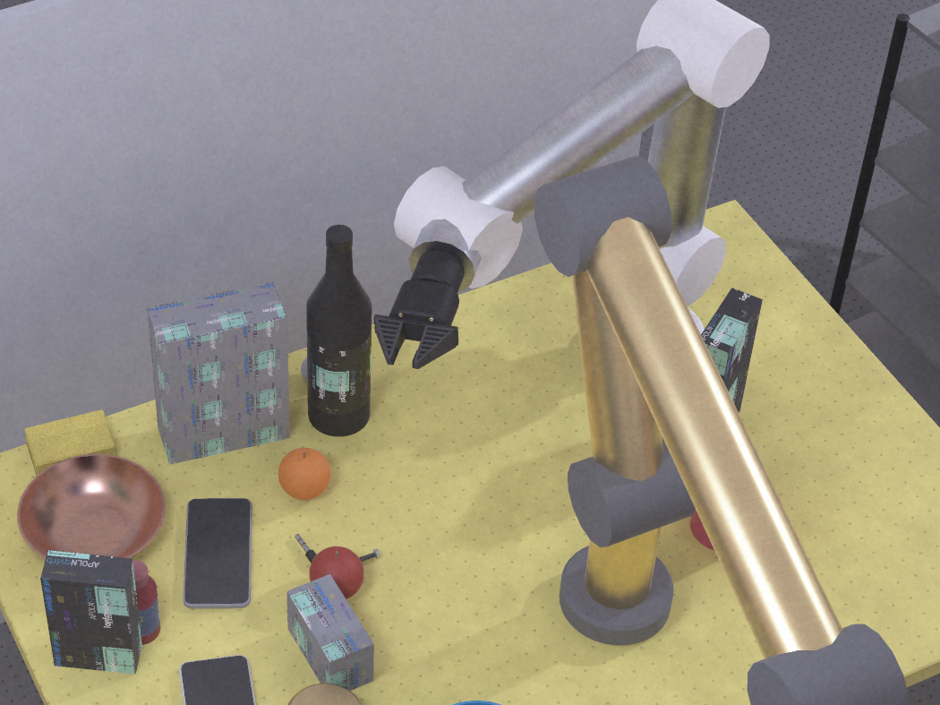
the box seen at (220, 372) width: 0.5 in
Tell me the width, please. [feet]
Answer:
That 0.5 in doesn't fit this picture. I'd estimate 0.5 ft.
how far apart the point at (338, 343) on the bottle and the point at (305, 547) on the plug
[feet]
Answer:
about 0.8 ft
